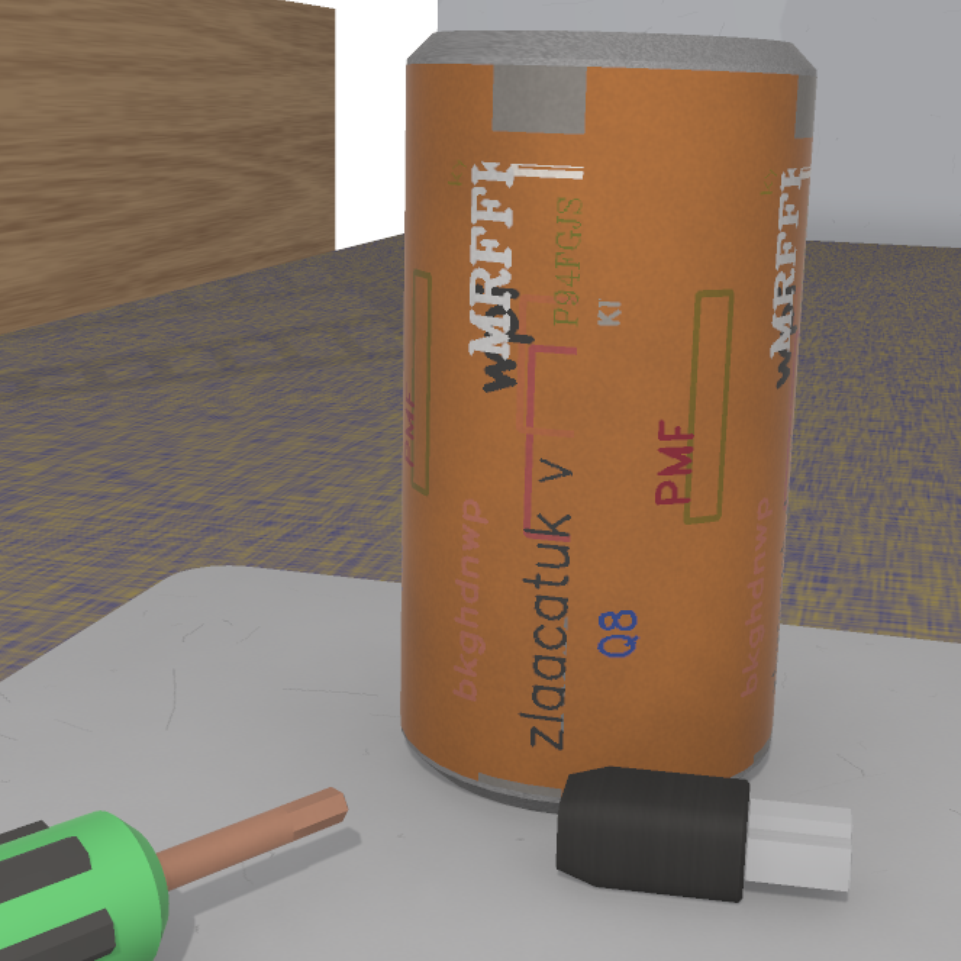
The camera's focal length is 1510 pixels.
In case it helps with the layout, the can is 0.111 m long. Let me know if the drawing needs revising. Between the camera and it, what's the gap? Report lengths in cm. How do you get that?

Physical size ≈ 11.1 cm (your figure)
Edge pixels: (602, 768), (612, 33)
Size in the image = √((612 - 602)² + (768 - 33)²) = 735 px
Distance from the camera = focal length × physical size / size in the image = 1510 × 11.1 / 735 = 22.8 cm
